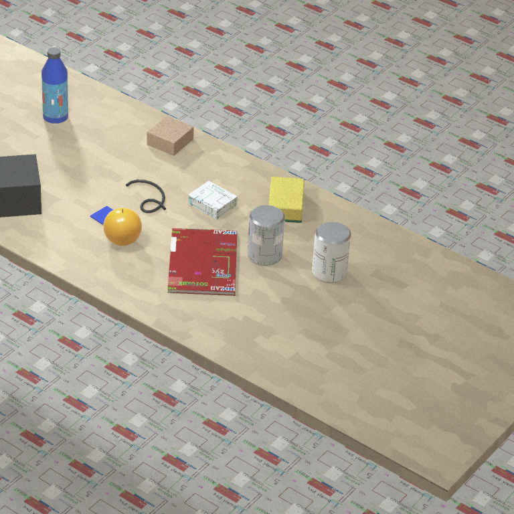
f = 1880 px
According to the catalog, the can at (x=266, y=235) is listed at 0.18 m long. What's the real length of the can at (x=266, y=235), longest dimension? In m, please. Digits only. 0.18
